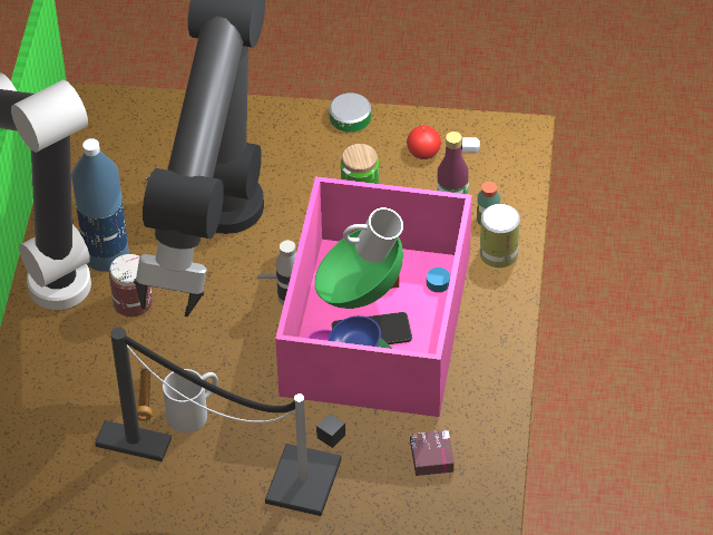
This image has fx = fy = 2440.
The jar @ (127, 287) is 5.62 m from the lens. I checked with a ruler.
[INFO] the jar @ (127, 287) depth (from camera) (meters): 5.62
